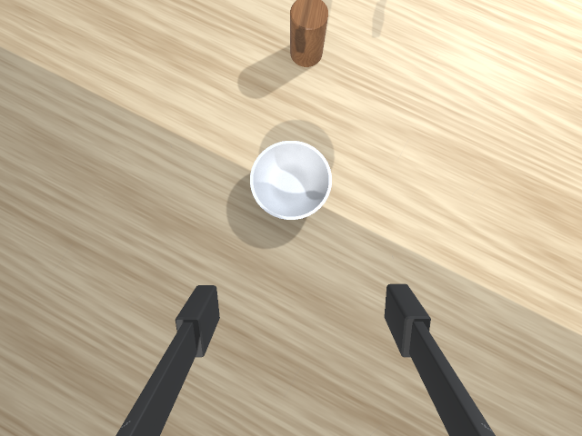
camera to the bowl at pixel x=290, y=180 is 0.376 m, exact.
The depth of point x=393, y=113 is 0.395 m.
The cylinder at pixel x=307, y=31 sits 0.342 m from the camera.
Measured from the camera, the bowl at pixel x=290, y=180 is 0.376 m away.
